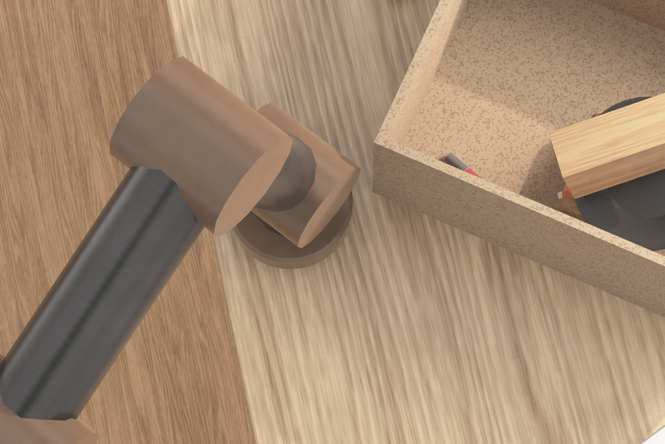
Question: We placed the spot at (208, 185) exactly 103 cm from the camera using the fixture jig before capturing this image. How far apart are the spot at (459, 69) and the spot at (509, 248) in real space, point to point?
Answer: 16 cm

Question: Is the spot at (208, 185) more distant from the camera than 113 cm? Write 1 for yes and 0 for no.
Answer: 0

